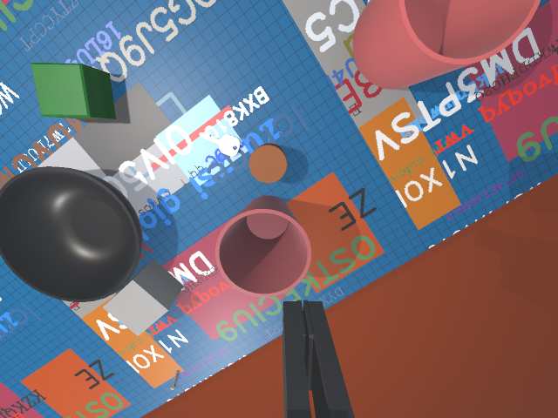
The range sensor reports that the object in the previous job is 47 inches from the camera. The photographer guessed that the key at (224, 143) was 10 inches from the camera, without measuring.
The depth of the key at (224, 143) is 11 inches.
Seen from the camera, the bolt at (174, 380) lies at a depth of 14 inches.
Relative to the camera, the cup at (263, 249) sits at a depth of 11 inches.
